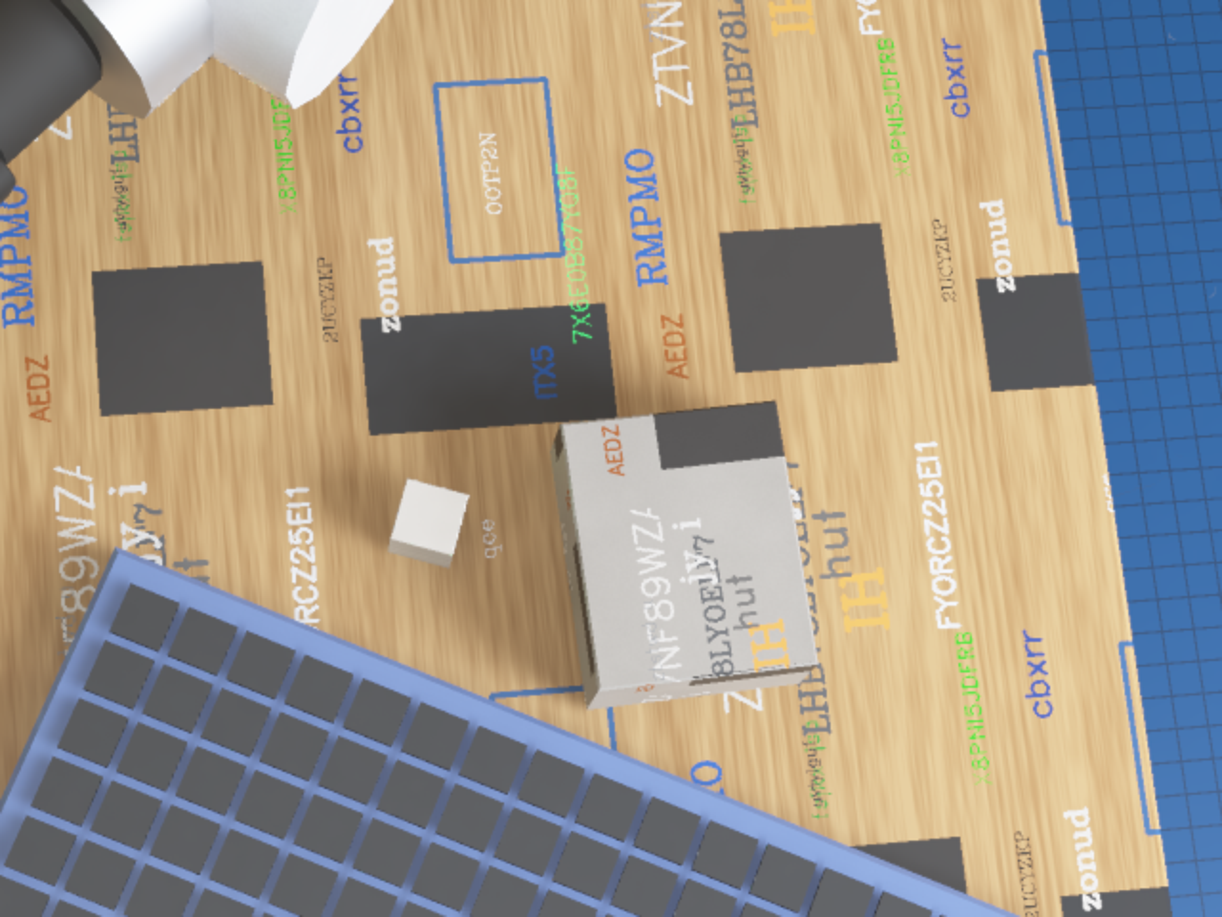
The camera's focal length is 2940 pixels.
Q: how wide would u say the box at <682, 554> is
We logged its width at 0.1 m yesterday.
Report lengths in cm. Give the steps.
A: Physical span = 10.0 cm (from the question)
Answer: 10.0 cm
